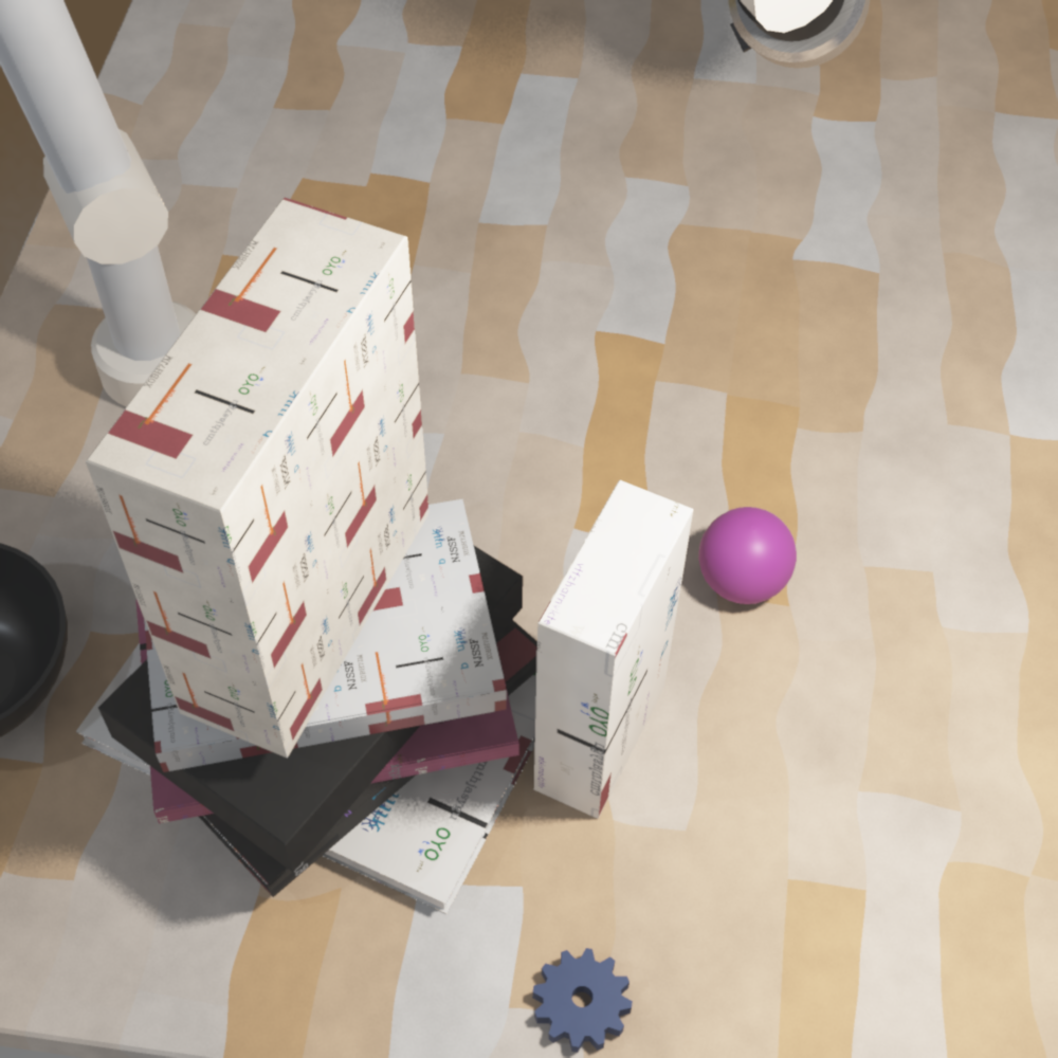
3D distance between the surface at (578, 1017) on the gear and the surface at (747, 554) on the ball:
27.1 centimetres
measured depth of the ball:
88.6 centimetres
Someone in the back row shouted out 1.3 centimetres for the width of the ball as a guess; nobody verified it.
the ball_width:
5.5 centimetres
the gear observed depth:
77.9 centimetres
